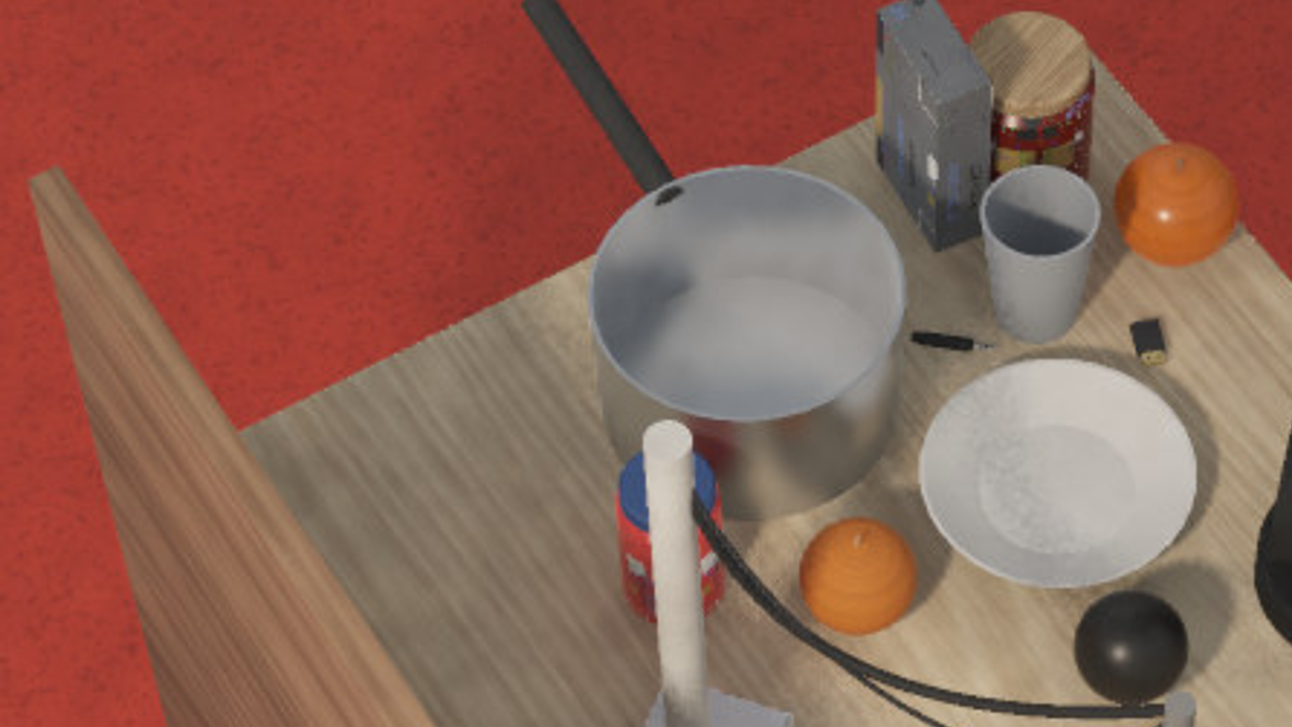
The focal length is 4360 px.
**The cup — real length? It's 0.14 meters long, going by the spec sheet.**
0.14 meters

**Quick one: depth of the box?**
3.44 meters

